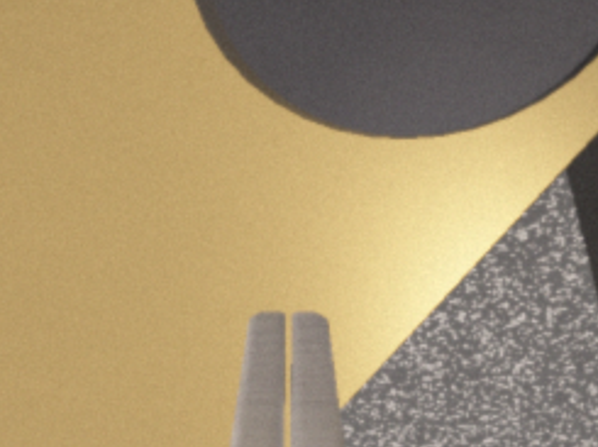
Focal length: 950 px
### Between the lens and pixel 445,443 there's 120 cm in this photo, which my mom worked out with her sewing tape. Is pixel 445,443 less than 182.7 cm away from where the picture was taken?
Yep.

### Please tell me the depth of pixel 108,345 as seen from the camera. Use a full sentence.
The distance from the camera to pixel 108,345 is 28.9 cm.

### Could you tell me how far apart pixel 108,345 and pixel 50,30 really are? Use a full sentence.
Measured in 3D, the distance from pixel 108,345 to pixel 50,30 is 11.2 cm.

